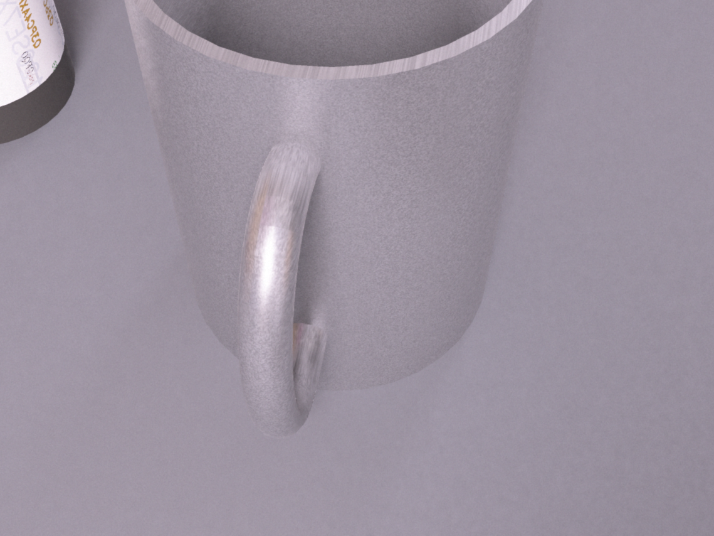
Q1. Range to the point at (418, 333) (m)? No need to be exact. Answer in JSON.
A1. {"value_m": 0.24}

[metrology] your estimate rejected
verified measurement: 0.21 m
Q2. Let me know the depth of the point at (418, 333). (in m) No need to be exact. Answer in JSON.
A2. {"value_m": 0.21}

